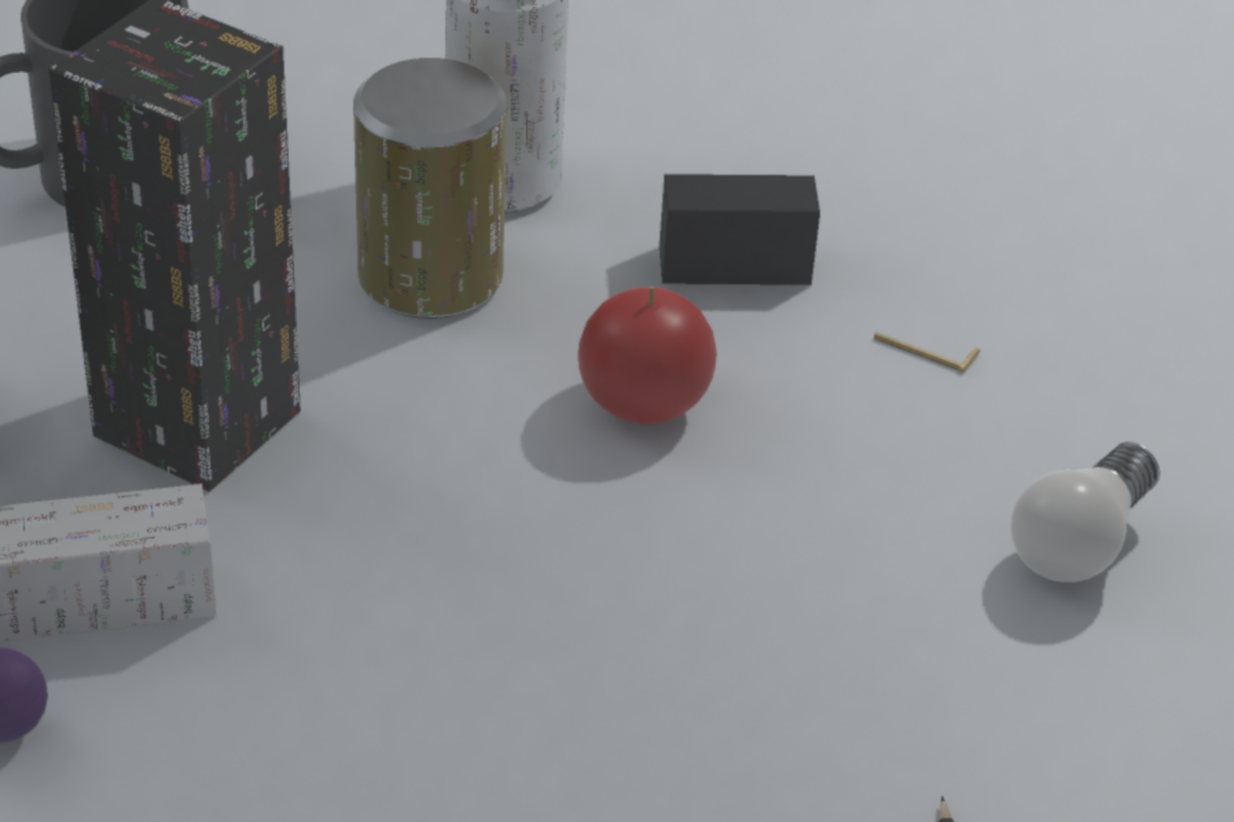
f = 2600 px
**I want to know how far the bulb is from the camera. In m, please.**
About 1.134m from the camera.

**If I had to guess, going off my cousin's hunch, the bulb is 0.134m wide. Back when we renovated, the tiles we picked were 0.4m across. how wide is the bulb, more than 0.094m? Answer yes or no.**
no

